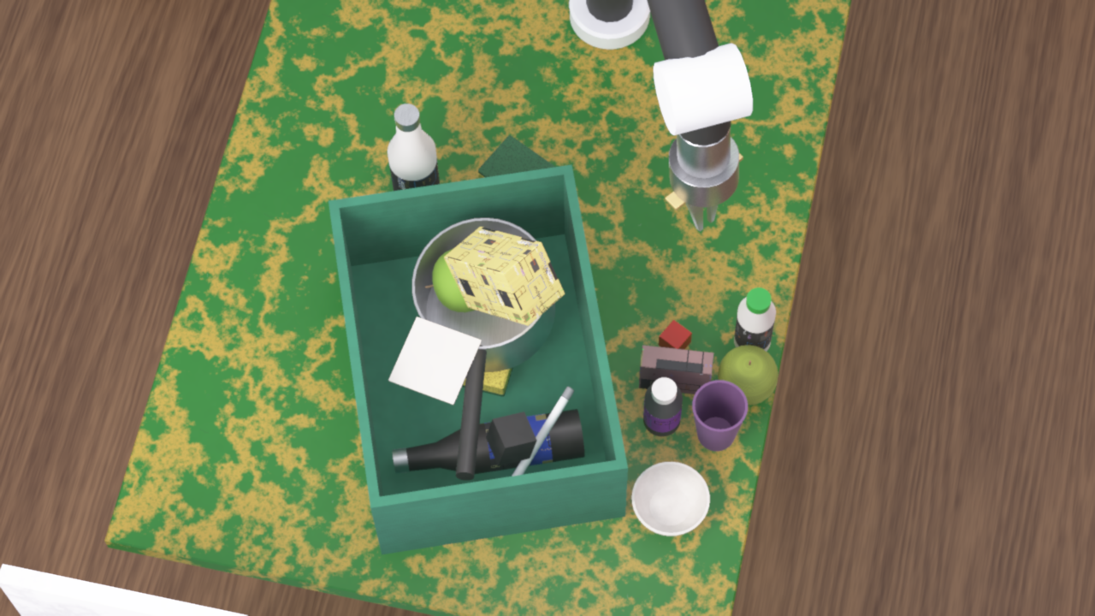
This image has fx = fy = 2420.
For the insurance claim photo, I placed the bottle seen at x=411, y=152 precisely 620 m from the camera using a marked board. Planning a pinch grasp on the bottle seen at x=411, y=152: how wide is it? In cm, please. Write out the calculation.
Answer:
620 m can't be right, so I'll go by the picture.
Depth ≈ 298.6 cm
Opposite edges: (387, 149), (433, 142)
Size in the image = sqrt((433 - 387)^2 + (149 - 142)^2) = 47 px
Real size = depth * size in the image / focal length = 298.6 * 47 / 2420 = 5.8 cm
